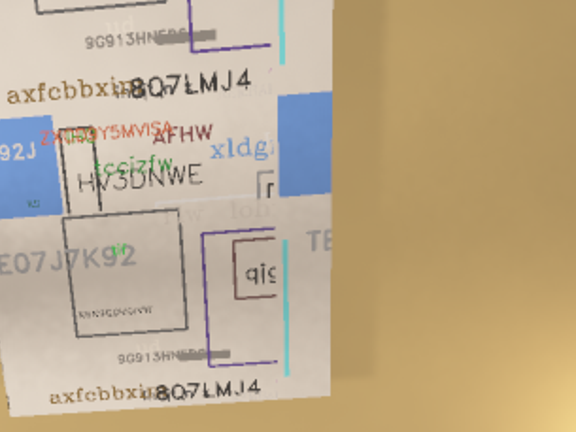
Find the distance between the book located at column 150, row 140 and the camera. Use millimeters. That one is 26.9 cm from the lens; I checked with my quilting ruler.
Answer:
269 mm
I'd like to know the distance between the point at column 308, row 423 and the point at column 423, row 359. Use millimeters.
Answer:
~54 mm
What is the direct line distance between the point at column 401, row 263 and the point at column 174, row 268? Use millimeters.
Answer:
~91 mm
